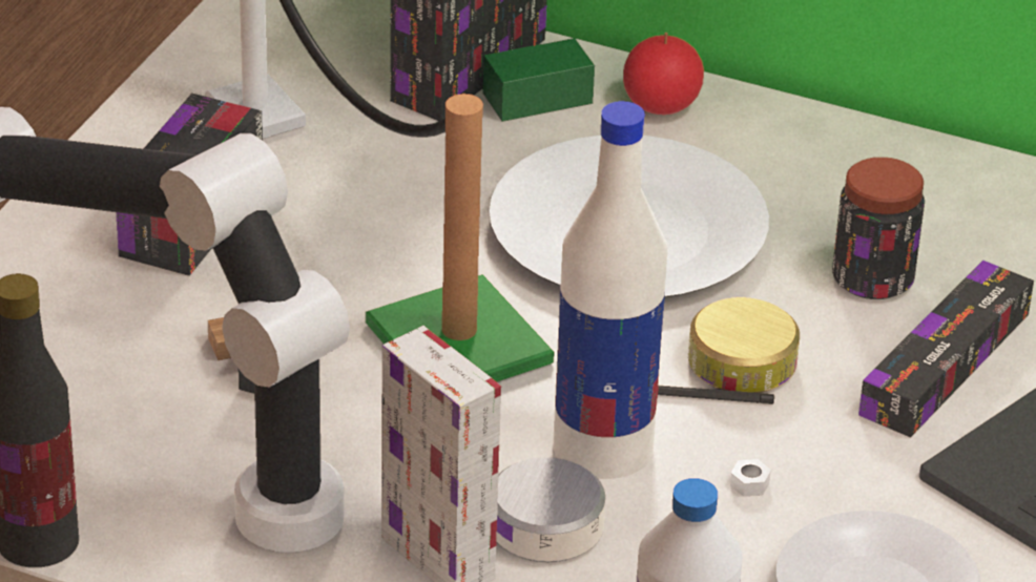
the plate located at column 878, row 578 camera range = 2.4 meters
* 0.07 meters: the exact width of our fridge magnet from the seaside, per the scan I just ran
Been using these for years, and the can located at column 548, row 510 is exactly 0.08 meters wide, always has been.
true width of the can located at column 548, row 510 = 0.08 meters
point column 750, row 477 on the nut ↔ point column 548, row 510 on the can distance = 0.18 meters
